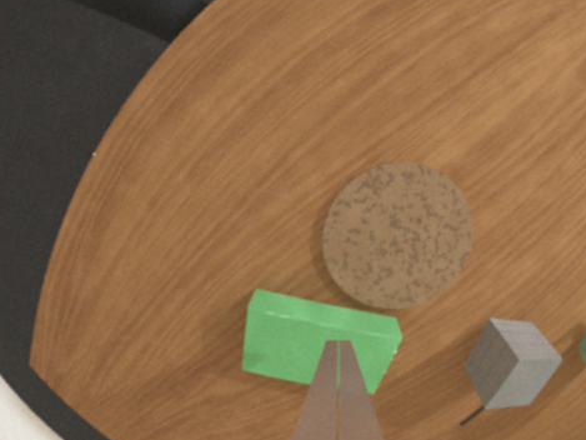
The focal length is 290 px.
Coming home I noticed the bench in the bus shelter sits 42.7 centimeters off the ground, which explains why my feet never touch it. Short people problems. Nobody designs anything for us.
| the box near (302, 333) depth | 16.4 centimeters |
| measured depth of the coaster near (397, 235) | 15.9 centimeters |
